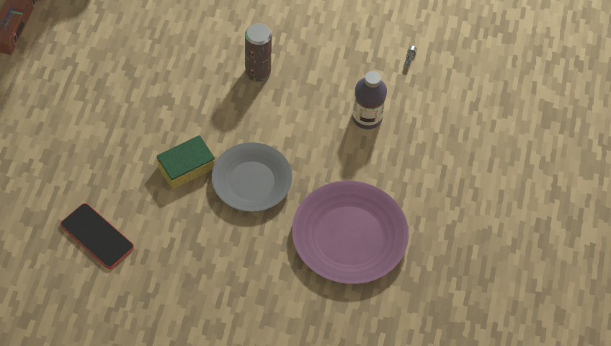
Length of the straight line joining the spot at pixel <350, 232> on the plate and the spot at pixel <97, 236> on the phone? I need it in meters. 0.48 m
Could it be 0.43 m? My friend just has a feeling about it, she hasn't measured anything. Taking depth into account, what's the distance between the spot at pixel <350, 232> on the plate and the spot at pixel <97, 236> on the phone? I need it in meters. 0.48 m
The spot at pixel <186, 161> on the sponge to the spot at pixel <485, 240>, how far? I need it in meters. 0.59 m
